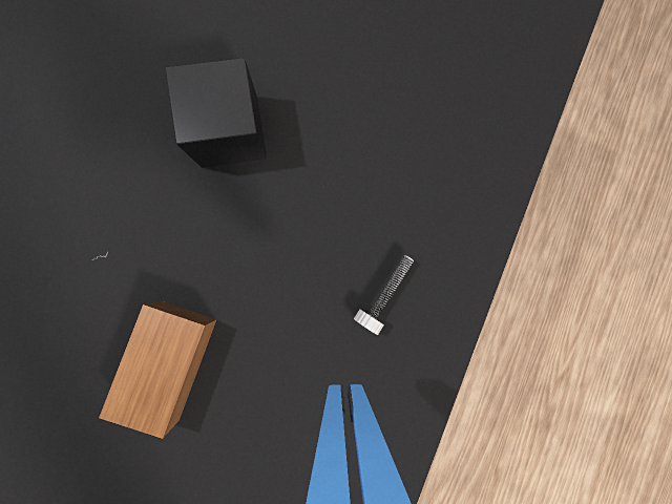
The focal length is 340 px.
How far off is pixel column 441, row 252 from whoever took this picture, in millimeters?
247
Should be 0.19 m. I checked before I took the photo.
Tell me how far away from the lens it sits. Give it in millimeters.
190
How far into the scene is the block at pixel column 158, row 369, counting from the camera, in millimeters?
158
